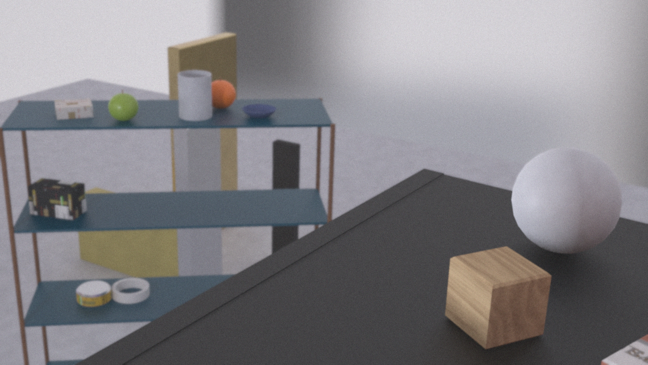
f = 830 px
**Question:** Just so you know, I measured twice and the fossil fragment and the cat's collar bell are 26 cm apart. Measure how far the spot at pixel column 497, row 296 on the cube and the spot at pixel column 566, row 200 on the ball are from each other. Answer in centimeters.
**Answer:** 9

